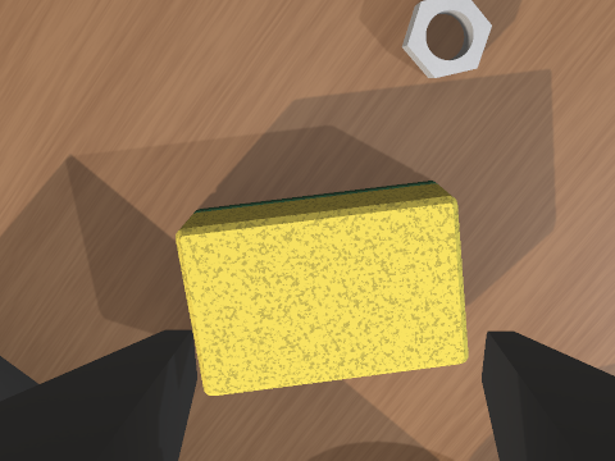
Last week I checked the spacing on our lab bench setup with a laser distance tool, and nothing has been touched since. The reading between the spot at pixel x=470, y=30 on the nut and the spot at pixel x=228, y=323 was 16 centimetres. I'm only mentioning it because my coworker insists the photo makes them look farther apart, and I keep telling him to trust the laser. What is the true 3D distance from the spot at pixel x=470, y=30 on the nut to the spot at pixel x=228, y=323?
16 centimetres
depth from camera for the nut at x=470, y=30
about 26 centimetres
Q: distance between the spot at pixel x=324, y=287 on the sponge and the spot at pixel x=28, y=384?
about 15.9 centimetres
